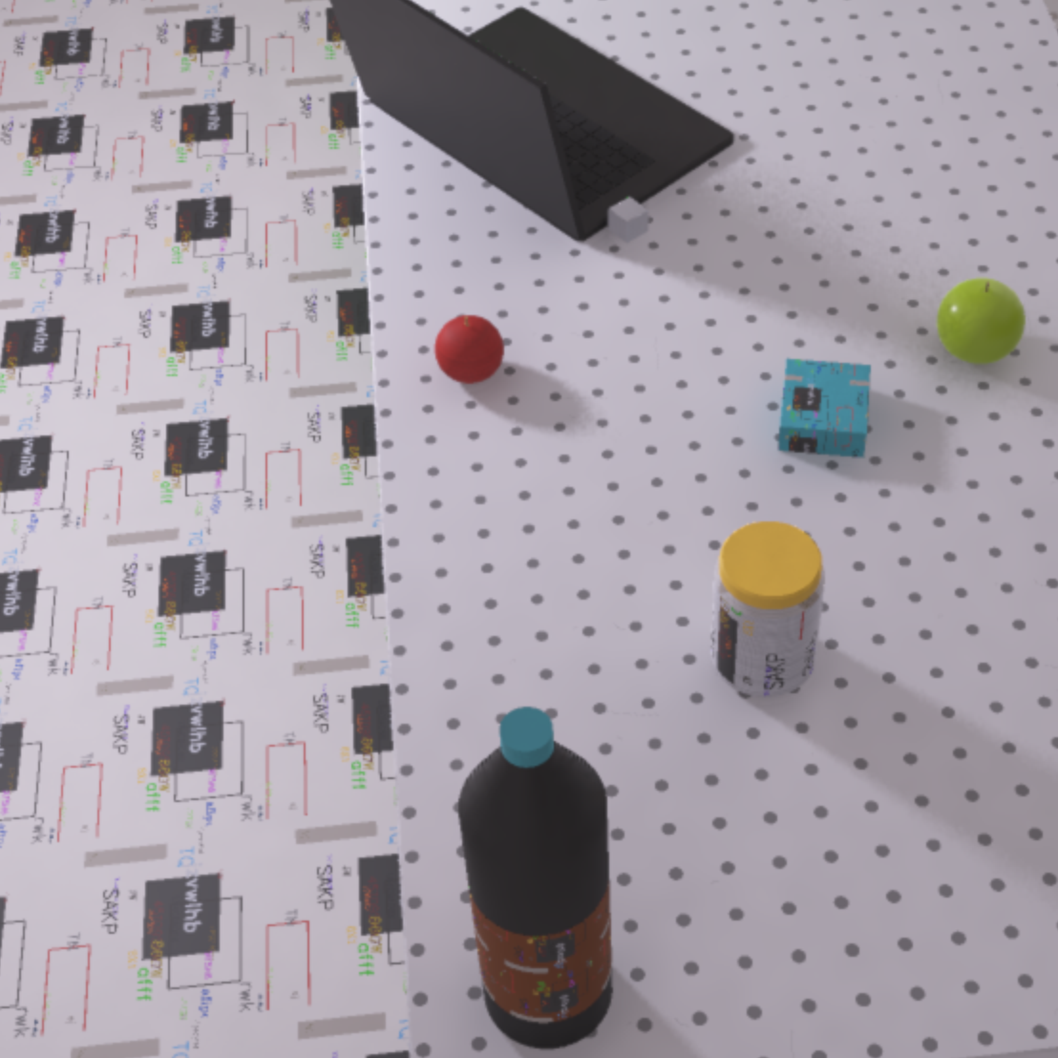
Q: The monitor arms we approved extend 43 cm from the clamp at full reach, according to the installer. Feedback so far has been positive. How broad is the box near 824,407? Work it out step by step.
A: Distance: about 159.1 cm
Opposite edges: (781, 404), (867, 411)
Apparent size = sqrt((867 - 781)^2 + (411 - 404)^2) = 86 px
Focal length: about 1880 px
True size = distance * apparent size / focal length = 159.1 * 86 / 1880 = 7.3 cm
